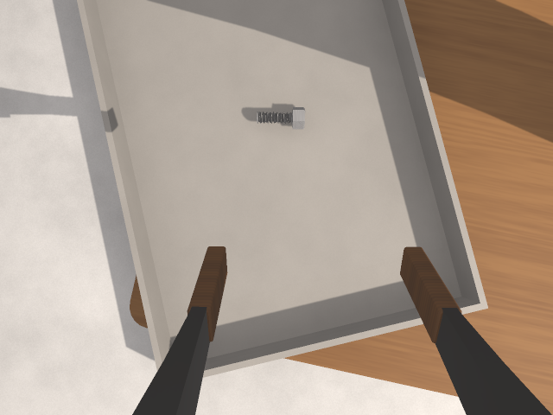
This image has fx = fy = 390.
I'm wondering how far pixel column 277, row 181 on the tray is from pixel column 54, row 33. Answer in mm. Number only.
185
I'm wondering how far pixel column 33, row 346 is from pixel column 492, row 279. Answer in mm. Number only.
302
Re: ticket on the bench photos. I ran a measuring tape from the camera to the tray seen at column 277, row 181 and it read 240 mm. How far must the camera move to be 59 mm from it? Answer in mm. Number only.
181
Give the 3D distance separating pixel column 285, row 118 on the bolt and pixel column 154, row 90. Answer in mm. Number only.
86
